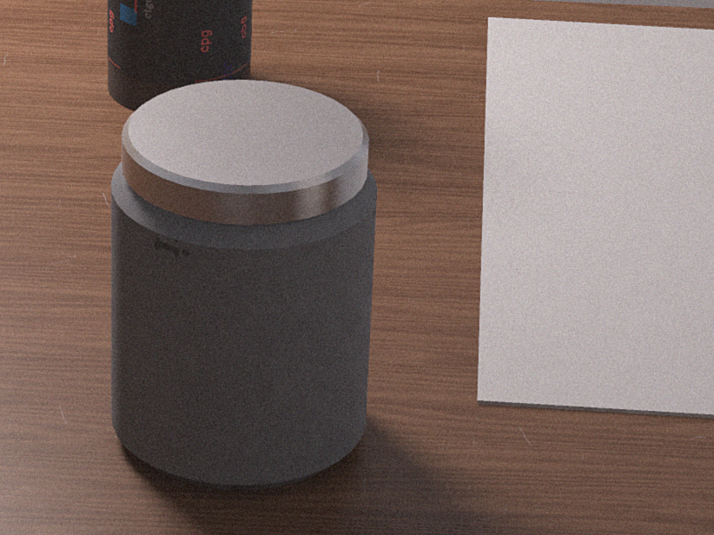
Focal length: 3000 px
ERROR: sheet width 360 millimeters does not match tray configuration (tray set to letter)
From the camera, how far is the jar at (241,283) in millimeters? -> 952
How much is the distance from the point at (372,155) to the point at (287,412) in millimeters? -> 255
